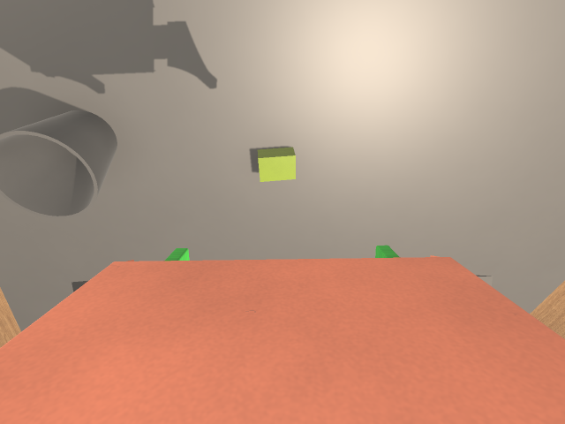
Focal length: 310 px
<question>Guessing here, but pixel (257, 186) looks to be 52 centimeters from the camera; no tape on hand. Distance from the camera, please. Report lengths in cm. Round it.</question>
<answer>39</answer>
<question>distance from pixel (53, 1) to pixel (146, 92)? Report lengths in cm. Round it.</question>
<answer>10</answer>
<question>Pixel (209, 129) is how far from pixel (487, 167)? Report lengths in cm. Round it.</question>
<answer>36</answer>
